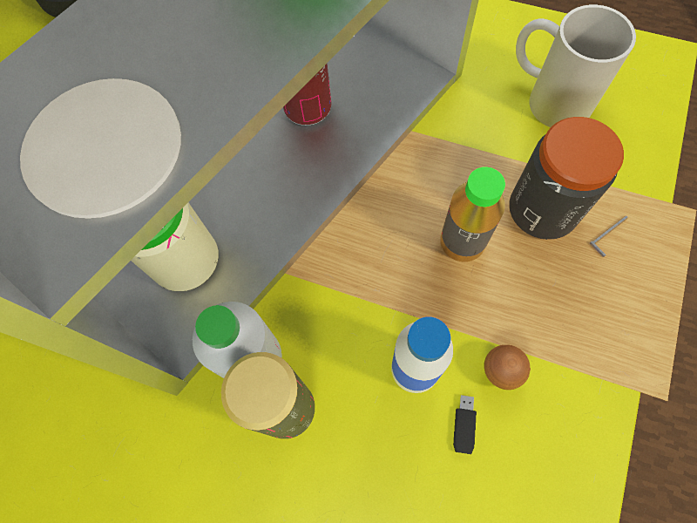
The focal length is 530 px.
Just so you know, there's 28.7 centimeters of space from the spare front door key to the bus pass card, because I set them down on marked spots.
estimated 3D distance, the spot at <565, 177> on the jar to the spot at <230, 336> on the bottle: 29.5 centimeters
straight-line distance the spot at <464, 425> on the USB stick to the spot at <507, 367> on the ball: 6.5 centimeters
